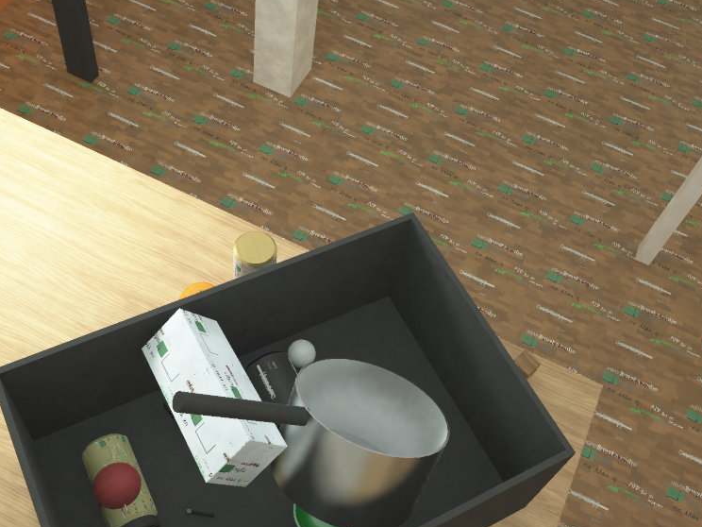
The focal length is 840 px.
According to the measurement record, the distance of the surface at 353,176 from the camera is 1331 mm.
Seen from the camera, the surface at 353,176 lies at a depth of 1331 mm.
